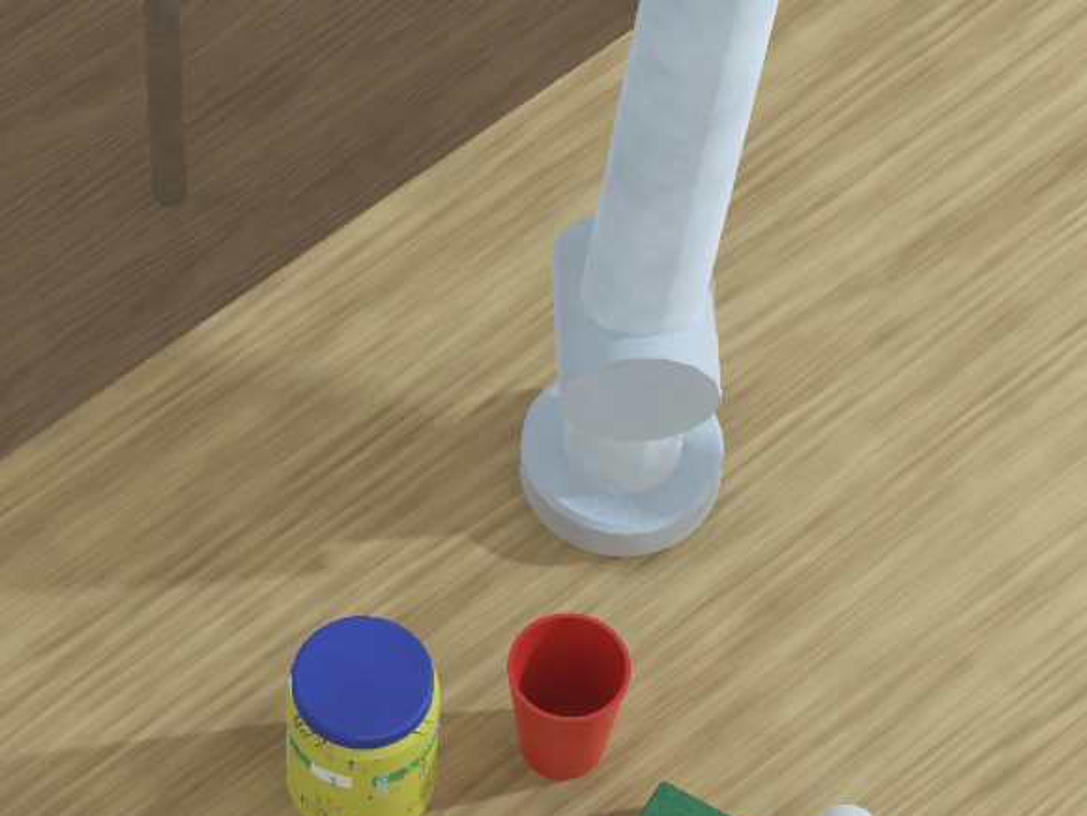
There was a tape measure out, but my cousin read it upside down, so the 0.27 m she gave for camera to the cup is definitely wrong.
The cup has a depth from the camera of 2.93 m.
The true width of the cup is 0.06 m.
